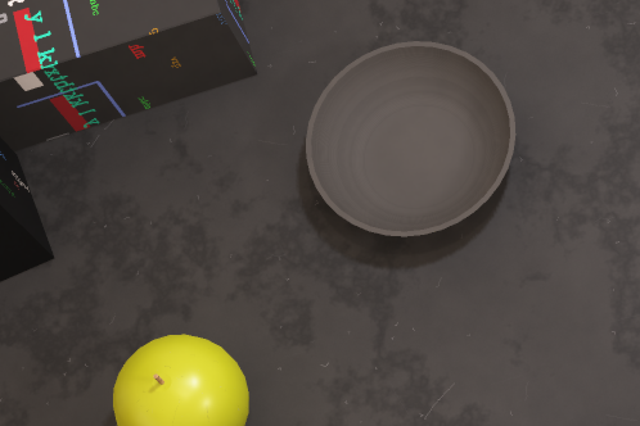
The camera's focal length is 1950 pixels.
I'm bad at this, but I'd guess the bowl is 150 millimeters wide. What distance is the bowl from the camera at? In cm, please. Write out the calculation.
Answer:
Real span: about 11.6 cm
Endpoints: (306, 138), (514, 138)
Span in pixels = 514 - 306 = 208 px
Depth = focal length * real span / span in pixels = 1950 * 11.6 / 208 = 108.8 cm
